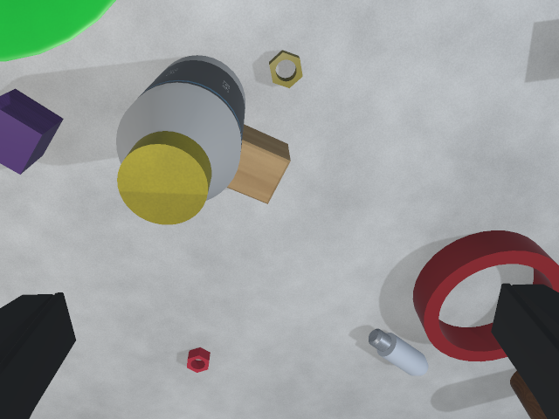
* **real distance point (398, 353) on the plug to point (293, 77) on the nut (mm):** 209
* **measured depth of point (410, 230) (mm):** 287
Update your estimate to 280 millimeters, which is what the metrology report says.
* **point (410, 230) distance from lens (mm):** 280
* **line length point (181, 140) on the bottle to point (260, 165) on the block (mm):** 85
